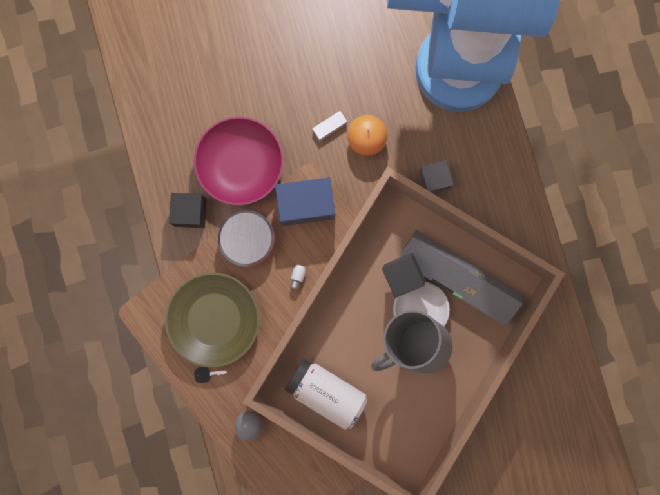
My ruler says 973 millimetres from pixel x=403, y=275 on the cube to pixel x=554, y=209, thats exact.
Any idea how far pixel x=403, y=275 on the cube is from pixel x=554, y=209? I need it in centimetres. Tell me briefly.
Using the given value, 97.3cm.
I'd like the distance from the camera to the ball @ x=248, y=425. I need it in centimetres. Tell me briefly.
The camera is 92.8cm from the ball @ x=248, y=425.
